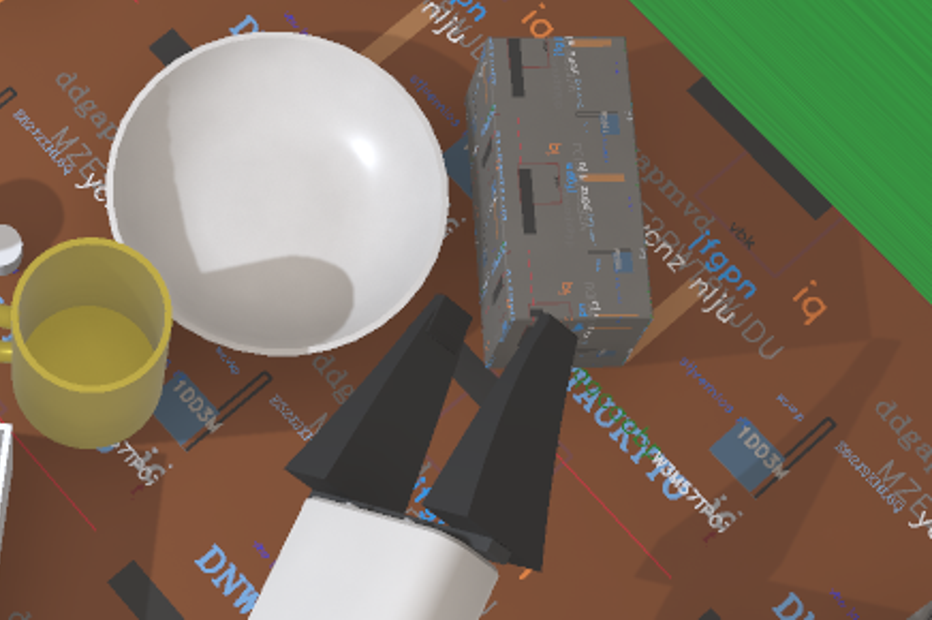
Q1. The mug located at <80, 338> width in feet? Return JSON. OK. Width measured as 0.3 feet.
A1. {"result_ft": 0.3}

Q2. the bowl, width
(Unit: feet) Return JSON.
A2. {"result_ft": 0.5}

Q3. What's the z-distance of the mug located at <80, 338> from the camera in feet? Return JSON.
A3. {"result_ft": 5}

